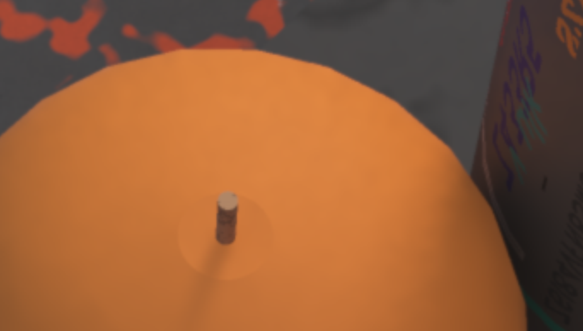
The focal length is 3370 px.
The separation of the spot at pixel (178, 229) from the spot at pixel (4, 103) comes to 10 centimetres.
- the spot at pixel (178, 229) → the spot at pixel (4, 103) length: 10 centimetres
